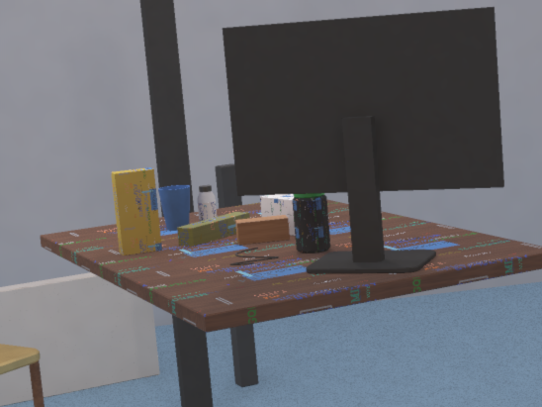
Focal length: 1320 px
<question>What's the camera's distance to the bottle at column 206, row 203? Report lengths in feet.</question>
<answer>Approx. 10.1 feet.</answer>
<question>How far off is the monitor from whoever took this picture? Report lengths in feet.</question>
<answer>Approx. 8 feet.</answer>
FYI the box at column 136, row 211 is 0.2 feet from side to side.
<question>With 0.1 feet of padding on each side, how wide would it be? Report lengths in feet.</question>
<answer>0.4 feet.</answer>
